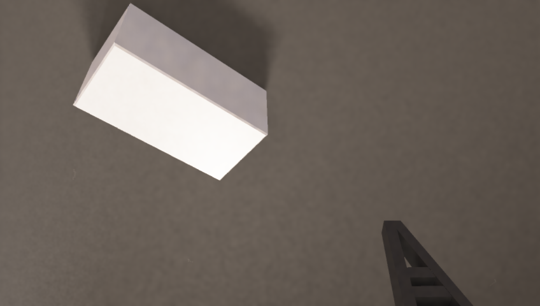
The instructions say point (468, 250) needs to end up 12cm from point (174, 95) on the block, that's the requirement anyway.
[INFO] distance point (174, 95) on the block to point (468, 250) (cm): 15.1
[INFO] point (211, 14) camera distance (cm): 12.9
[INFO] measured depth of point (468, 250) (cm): 20.7
